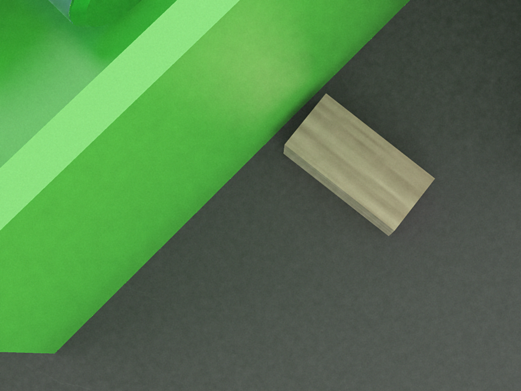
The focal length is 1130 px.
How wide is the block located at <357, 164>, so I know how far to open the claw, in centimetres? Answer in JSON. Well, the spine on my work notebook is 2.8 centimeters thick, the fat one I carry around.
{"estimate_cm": 3}
